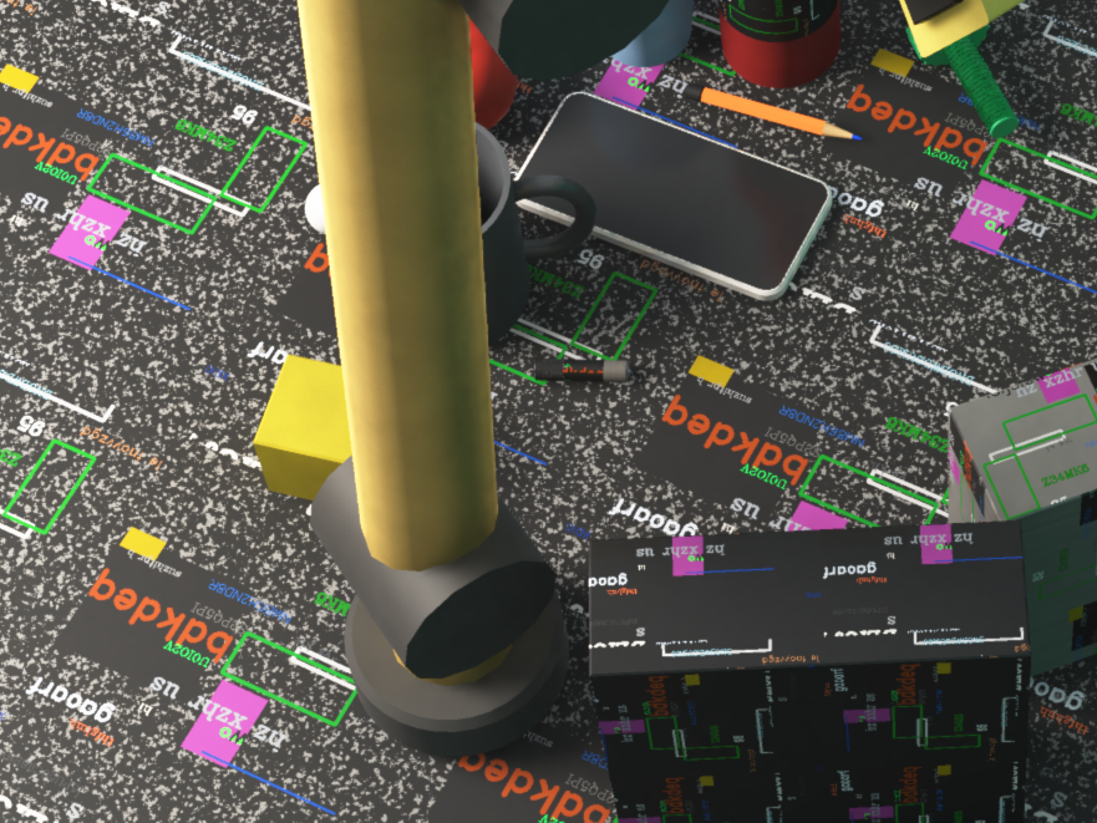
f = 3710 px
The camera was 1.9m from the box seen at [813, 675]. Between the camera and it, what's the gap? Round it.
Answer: 1.9m
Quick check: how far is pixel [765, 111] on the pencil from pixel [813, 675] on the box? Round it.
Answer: 0.6m
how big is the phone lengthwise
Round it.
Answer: 0.2m
